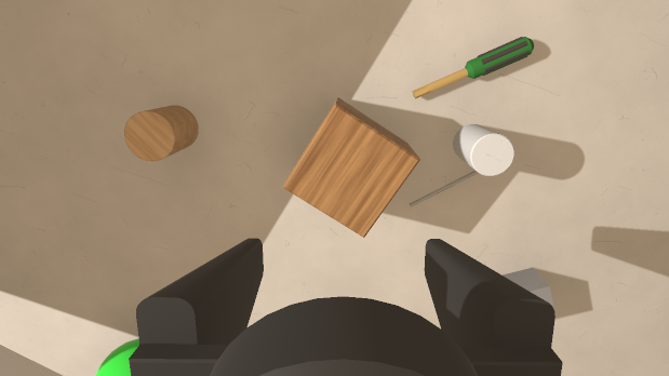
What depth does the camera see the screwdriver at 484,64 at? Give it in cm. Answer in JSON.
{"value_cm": 27.5}
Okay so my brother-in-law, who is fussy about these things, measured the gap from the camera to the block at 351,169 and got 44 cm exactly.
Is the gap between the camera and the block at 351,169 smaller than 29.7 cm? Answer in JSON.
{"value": false}
